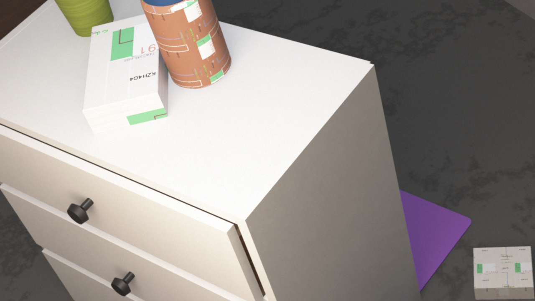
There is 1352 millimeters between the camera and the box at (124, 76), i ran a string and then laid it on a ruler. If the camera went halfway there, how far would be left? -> 676 millimeters
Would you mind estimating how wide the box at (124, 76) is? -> About 124 millimeters
